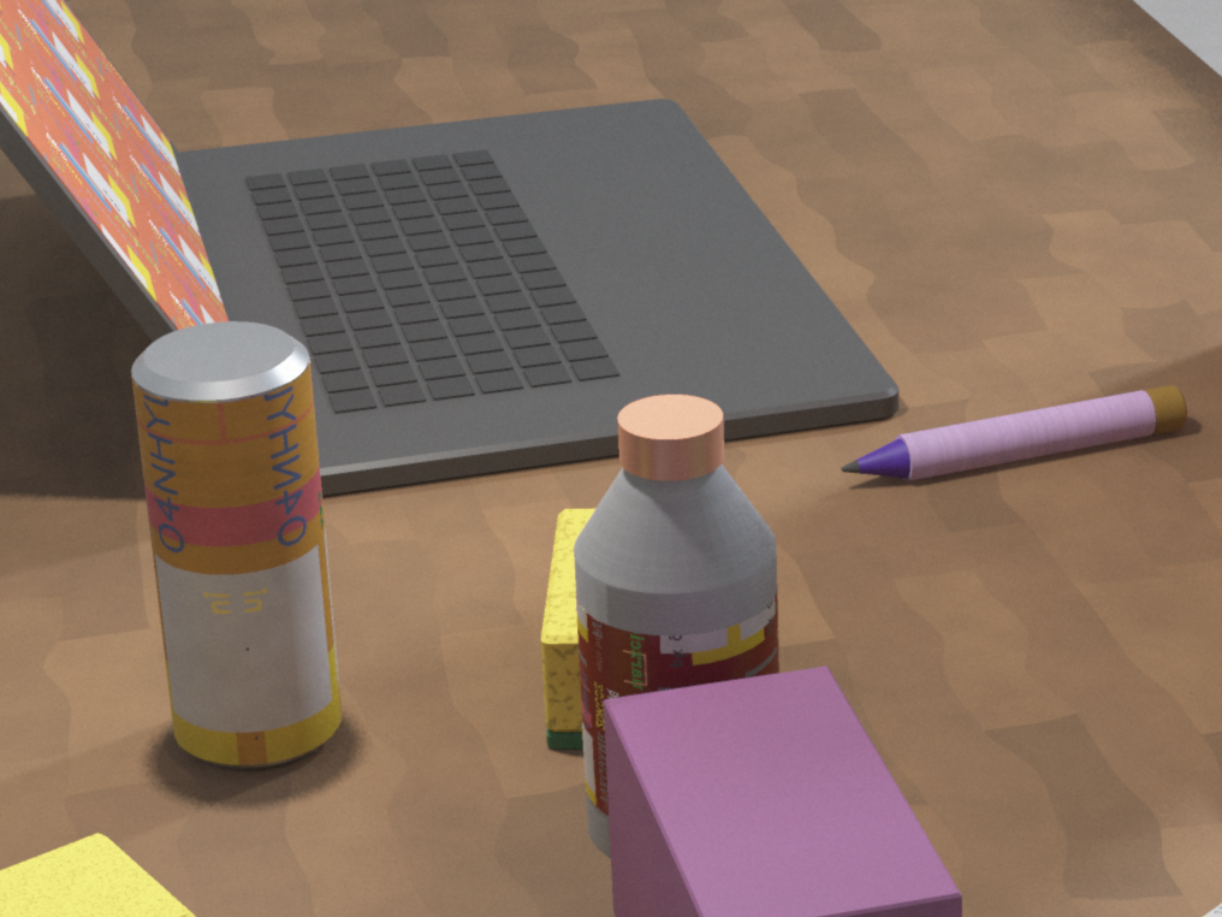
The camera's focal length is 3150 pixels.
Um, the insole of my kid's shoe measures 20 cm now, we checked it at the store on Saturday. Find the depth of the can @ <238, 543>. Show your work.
Actual size: about 5.2 cm
Endpoints: (152, 556), (324, 536)
Apparent size = sqrt((324 - 152)^2 + (556 - 536)^2) = 173 px
Depth = focal length * actual size / apparent size = 3150 * 5.2 / 173 = 94.7 cm
